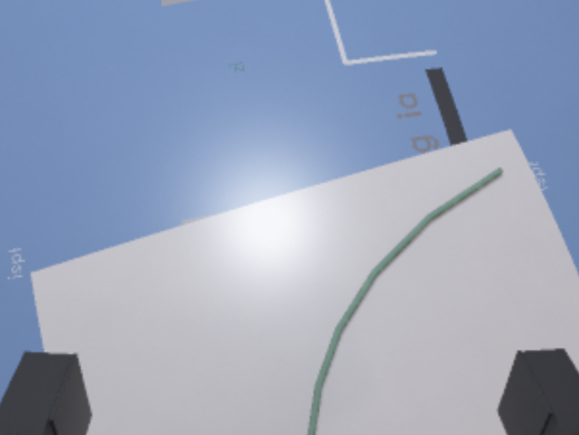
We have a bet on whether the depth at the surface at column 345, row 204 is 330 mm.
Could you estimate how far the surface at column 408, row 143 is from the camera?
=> 268 mm
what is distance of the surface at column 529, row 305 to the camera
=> 237 mm
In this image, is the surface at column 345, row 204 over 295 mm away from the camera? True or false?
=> false
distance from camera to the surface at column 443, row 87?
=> 279 mm
